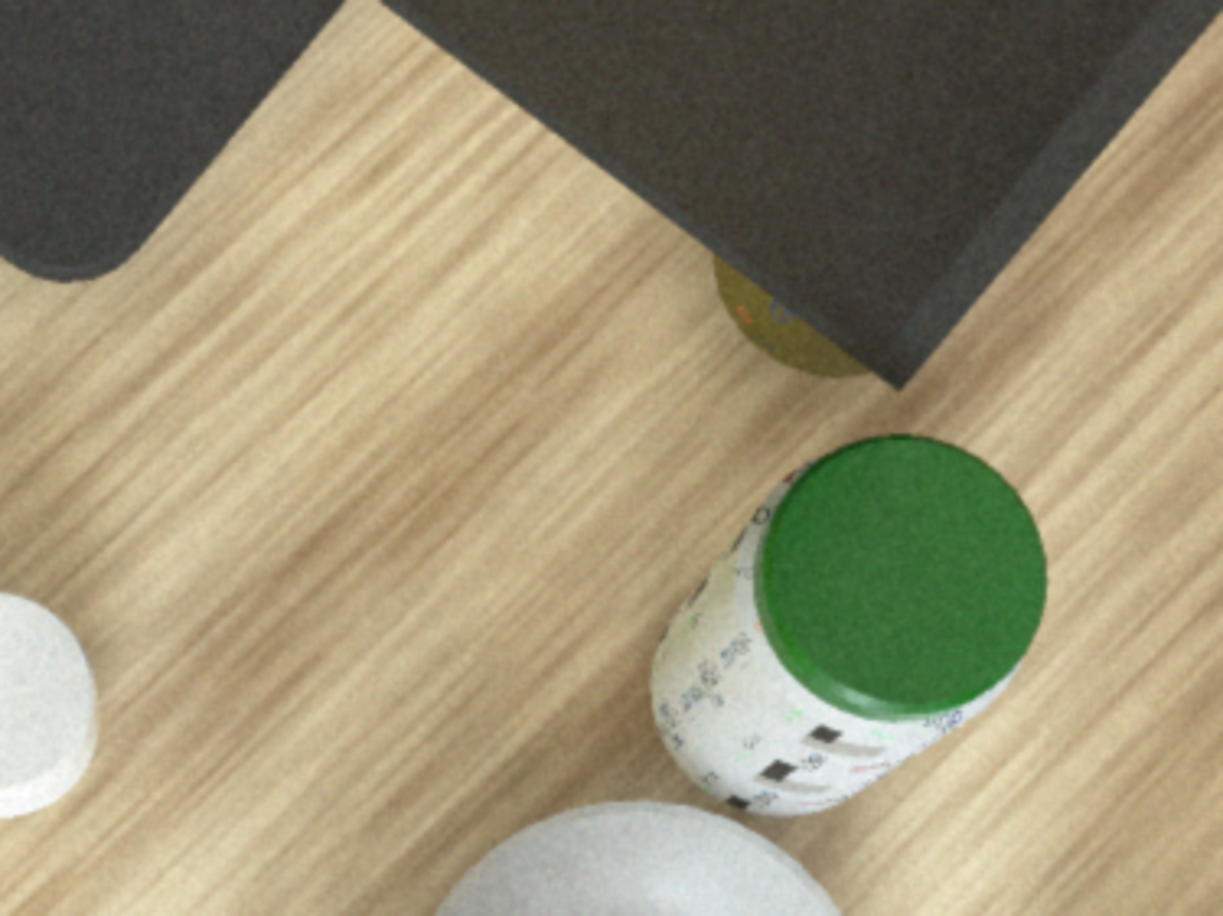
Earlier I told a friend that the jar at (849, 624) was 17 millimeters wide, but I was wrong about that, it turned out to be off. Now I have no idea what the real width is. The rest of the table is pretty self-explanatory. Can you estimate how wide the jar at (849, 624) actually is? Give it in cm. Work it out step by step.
Distance ≈ 65.4 cm
Opposite edges: (763, 502), (924, 744)
Size in pixels = √((924 − 763)² + (744 − 502)²) = 291 px
Focal length ≈ 2870 px
Physical size = distance × size in pixels / focal length = 65.4 × 291 / 2870 = 6.6 cm
